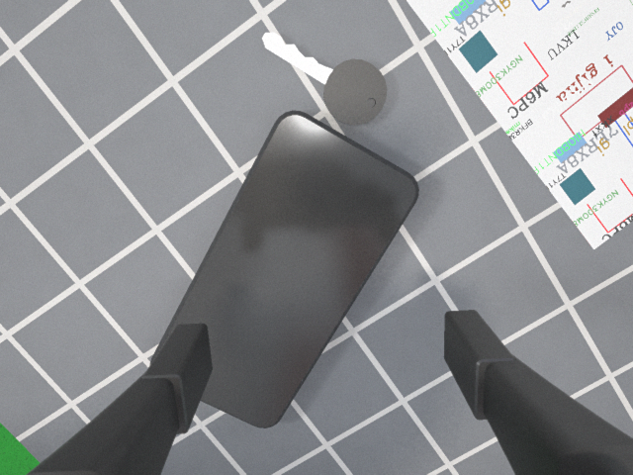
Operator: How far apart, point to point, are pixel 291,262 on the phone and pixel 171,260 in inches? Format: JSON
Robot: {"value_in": 2.3}
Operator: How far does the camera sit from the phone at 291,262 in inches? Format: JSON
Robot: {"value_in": 8.5}
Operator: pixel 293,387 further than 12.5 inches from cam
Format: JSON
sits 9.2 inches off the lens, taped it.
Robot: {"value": false}
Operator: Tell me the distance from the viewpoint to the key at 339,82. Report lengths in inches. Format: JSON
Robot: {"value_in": 7.9}
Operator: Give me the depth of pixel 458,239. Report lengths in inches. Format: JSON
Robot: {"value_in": 8.8}
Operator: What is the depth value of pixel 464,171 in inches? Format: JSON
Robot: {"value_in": 8.5}
